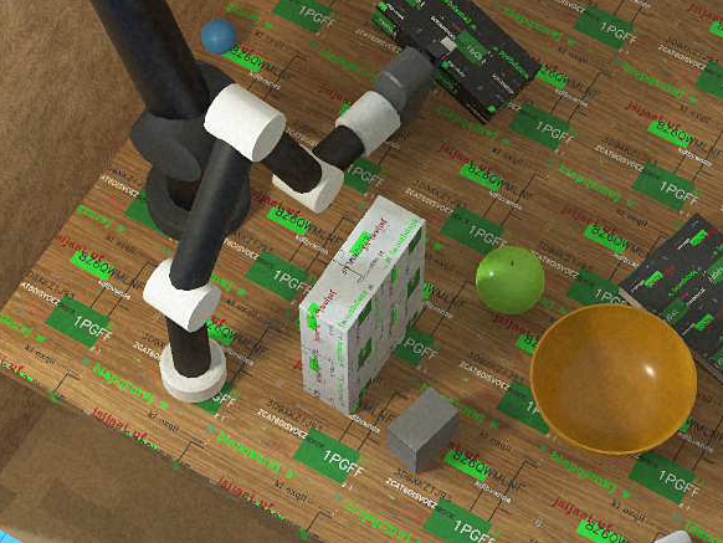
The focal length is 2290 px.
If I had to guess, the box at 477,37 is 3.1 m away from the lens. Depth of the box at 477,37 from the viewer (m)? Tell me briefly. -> Roughly 2.63 meters.
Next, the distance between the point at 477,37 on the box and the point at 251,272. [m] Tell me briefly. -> Around 0.37 meters.
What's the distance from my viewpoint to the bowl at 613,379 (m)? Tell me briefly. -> Close to 2.53 meters.
